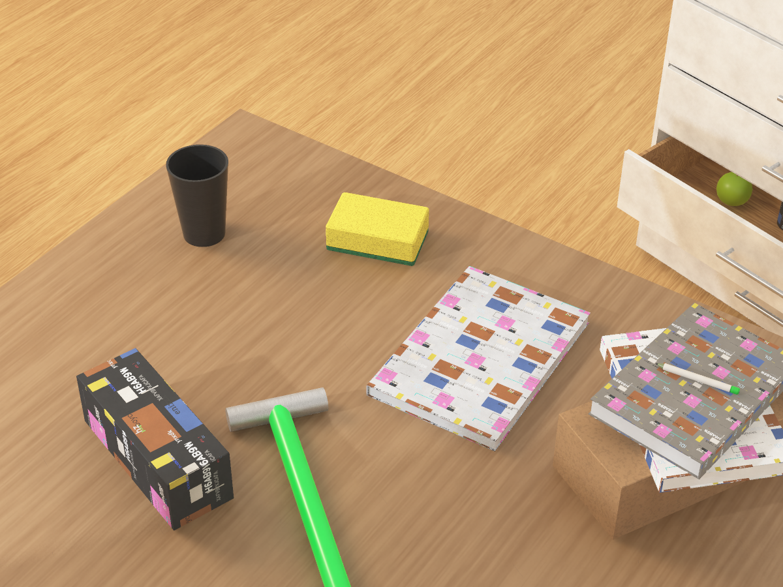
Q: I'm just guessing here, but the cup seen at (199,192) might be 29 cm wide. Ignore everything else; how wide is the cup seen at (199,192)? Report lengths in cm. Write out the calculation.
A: Distance from the camera ≈ 180.4 cm
Endpoints: (174, 201), (226, 189)
Size in the image = √((226 - 174)² + (201 - 189)²) = 53 px
Focal length ≈ 1480 px
Real size = distance from the camera · size in the image / focal length = 180.4 · 53 / 1480 = 6.5 cm
